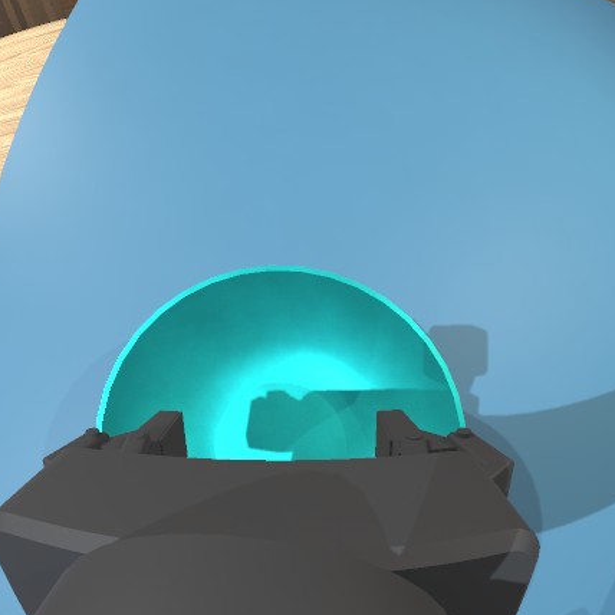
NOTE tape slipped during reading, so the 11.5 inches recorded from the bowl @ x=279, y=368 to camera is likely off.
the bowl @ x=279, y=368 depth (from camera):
9.2 inches.
